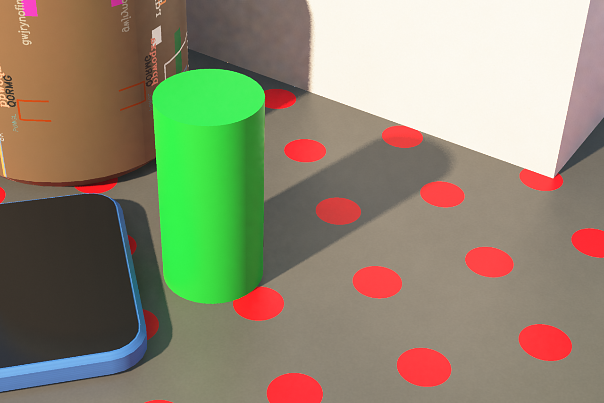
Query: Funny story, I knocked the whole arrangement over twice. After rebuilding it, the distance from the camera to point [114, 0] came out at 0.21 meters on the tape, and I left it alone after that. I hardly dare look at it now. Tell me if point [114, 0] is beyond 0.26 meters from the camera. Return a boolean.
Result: False
